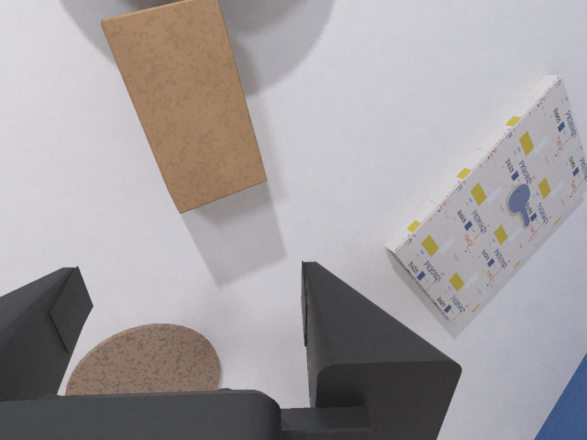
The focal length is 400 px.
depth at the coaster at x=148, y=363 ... 26.5 centimeters
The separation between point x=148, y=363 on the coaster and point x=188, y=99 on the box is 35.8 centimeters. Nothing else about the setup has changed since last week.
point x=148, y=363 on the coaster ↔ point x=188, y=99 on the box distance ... 35.8 centimeters
